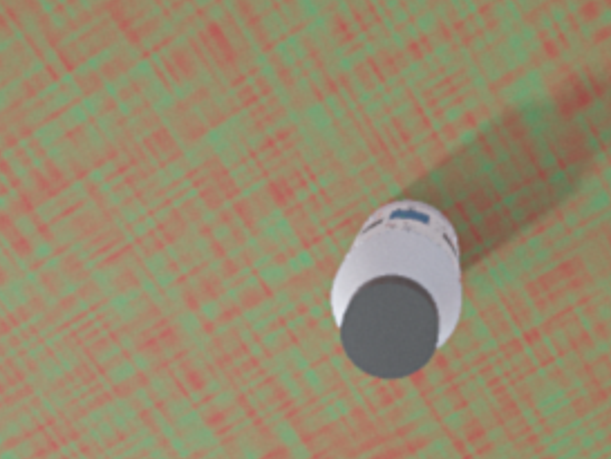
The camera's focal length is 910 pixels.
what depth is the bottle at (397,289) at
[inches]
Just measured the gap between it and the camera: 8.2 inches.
8.2
